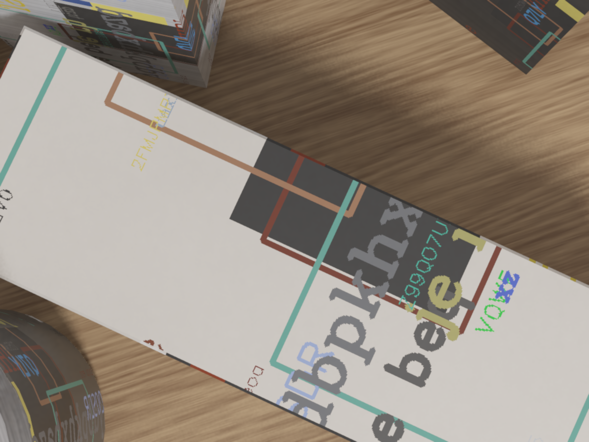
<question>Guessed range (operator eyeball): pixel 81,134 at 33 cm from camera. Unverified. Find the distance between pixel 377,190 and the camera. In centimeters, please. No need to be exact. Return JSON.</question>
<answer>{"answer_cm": 31}</answer>
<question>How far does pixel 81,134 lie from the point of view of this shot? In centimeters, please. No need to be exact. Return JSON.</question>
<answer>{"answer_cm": 32}</answer>
